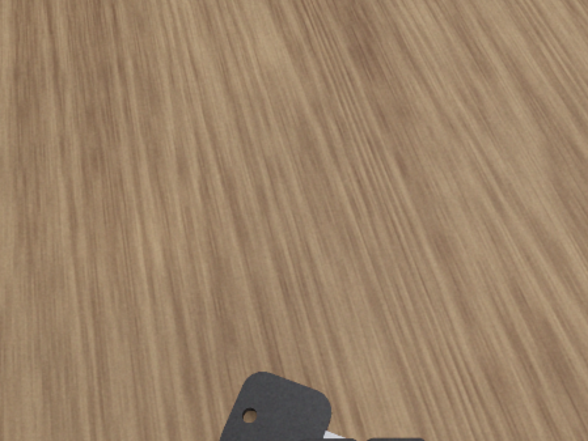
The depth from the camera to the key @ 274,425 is 16 centimetres.
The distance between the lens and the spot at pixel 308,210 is 20 centimetres.
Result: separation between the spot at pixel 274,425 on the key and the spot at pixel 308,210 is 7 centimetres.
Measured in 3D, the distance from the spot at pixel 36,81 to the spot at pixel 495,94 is 17 centimetres.
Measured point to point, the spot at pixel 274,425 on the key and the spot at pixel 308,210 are 7 centimetres apart.
